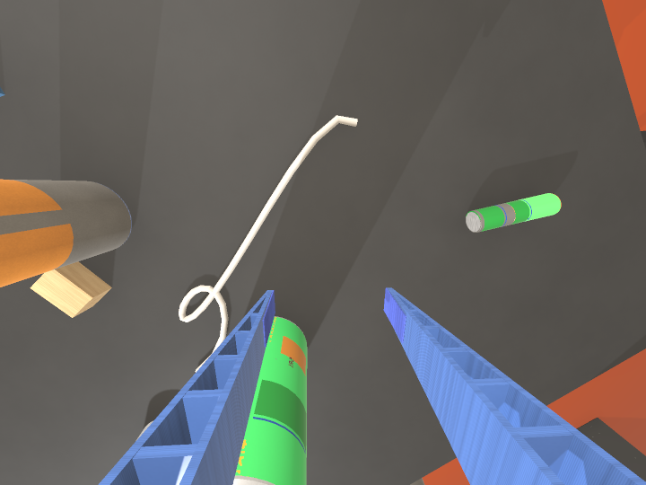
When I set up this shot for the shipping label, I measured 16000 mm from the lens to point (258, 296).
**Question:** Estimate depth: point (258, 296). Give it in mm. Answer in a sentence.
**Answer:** It looks closer to 198 mm, so I'd double-check that 16000 mm.

